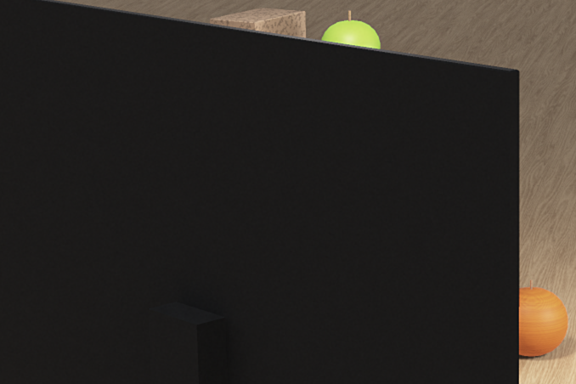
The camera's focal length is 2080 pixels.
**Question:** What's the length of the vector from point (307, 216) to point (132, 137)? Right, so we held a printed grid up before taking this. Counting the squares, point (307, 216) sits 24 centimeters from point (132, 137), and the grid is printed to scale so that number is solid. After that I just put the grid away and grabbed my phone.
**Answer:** 24 centimeters

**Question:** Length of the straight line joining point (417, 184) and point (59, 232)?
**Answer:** roughly 51 centimeters

